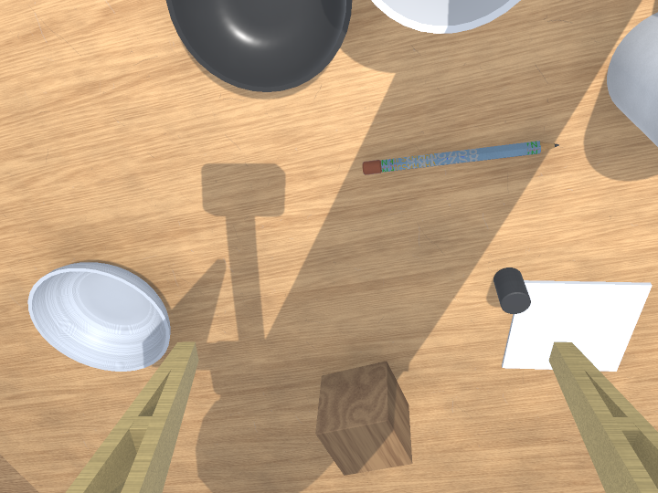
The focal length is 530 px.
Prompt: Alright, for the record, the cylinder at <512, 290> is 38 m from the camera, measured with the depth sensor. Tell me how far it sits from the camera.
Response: About 38.1 cm, going by the photo. Is 38 m a typo?

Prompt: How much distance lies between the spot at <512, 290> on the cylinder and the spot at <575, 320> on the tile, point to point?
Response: about 8.4 cm

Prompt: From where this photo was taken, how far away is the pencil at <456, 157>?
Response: about 34.5 cm

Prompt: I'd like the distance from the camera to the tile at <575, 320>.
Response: about 42.5 cm

